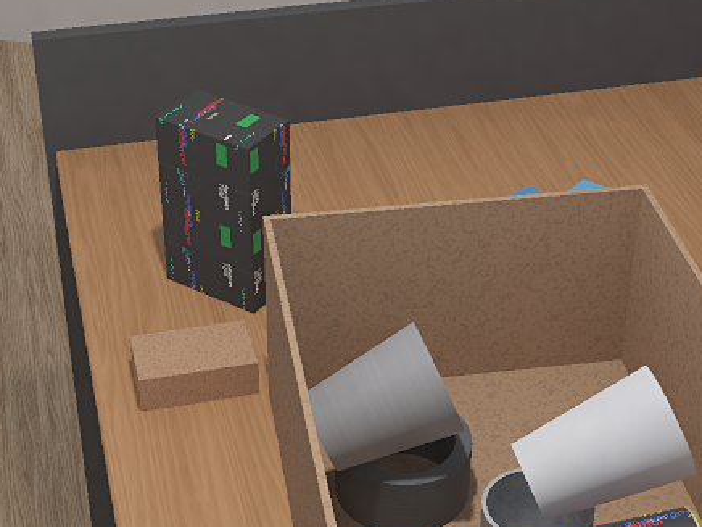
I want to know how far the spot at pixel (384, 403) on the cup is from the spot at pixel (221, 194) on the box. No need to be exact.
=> 0.31 metres.
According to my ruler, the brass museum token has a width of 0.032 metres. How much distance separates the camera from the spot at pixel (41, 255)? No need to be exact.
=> 2.99 metres.
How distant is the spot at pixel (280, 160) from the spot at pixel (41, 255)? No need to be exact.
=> 1.8 metres.
